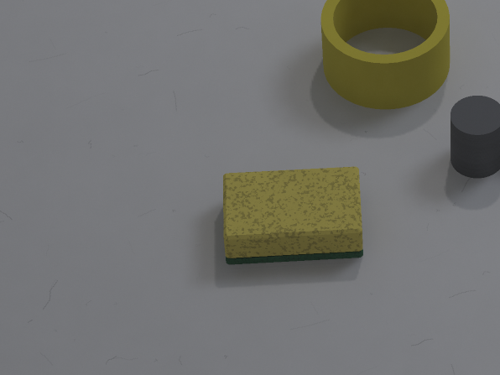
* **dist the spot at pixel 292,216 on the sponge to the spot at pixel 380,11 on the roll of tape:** 0.2 metres
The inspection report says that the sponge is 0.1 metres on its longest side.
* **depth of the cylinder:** 2 metres
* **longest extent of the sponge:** 0.1 metres
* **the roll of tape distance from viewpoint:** 2.1 metres
